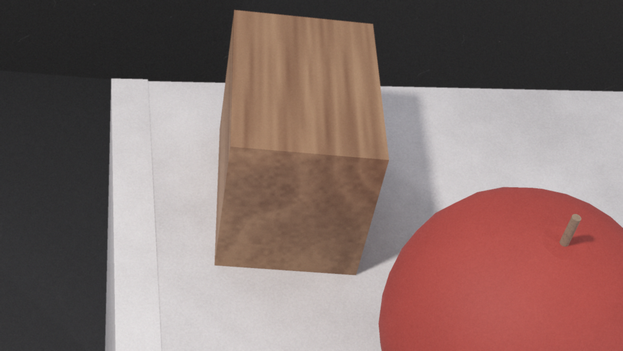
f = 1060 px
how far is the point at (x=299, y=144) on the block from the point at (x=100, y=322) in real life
32 cm
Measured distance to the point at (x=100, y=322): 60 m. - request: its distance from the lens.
Roughly 60 cm. The 60 m figure must have the wrong number or unit.
